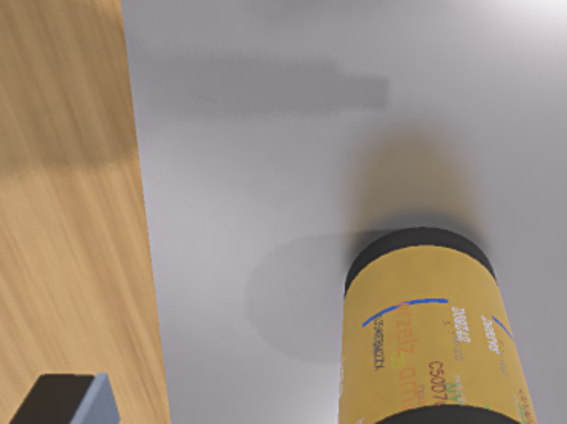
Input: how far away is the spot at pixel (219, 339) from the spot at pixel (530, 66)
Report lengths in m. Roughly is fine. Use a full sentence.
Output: Taking depth into account, the spot at pixel (530, 66) and the spot at pixel (219, 339) are 0.18 m apart.
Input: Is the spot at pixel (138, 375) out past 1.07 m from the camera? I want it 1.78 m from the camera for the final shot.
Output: no
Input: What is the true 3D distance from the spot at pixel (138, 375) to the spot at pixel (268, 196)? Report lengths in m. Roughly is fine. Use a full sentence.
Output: The 3D distance between the spot at pixel (138, 375) and the spot at pixel (268, 196) comes to 0.12 m.
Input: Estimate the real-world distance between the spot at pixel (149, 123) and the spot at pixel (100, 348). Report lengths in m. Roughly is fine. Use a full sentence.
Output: Measured point to point, the spot at pixel (149, 123) and the spot at pixel (100, 348) are 0.12 m apart.
